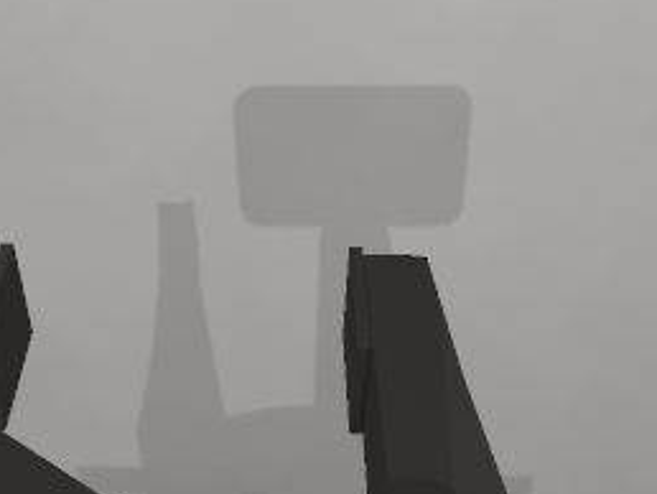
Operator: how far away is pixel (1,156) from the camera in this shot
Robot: ~23.5 cm.
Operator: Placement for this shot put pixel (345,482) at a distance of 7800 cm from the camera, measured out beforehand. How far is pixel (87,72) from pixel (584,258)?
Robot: ~13.7 cm.
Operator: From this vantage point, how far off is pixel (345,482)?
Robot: About 32.9 cm, going by the photo. Is 7800 cm a typo?
